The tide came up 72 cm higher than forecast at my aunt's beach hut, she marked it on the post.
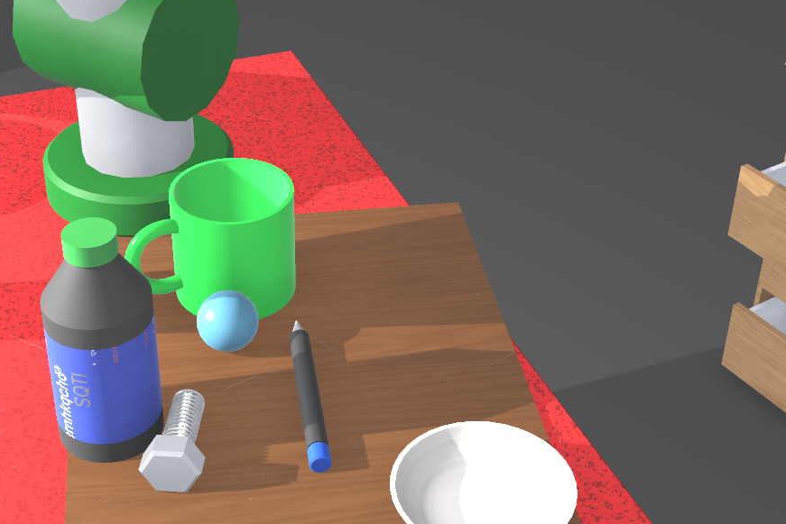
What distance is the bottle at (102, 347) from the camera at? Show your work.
Real span ≈ 6.0 cm
Edges: (47, 347), (155, 332)
Span in the image = √((155 - 47)² + (347 - 332)²) = 109 px
Focal length ≈ 1350 px
Depth = focal length · real span / span in the image = 1350 · 6.0 / 109 = 74.3 cm
